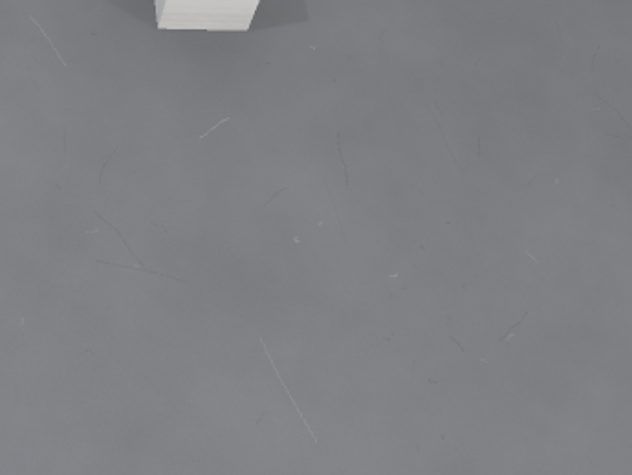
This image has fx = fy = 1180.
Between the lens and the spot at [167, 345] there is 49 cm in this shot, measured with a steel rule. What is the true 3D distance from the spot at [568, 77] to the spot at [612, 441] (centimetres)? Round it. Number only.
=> 19
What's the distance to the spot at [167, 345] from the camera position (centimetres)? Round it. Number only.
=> 49
